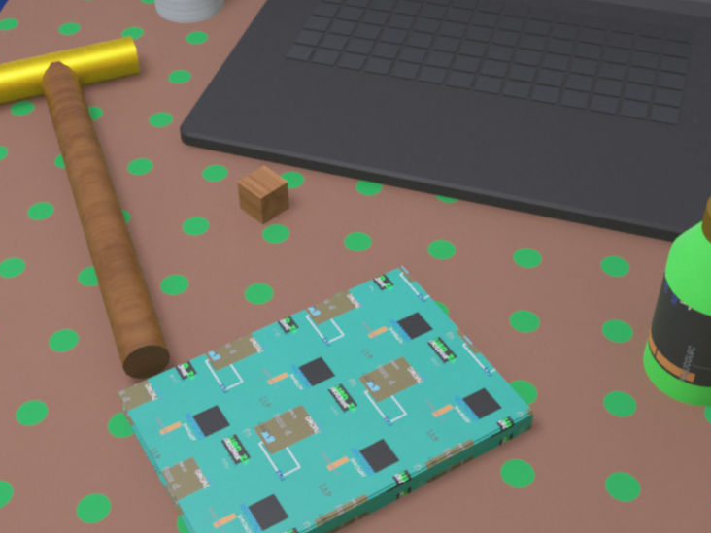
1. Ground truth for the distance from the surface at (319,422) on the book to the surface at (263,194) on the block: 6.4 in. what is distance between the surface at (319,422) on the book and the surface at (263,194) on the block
6.4 in
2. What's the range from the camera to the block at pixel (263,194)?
25.9 in
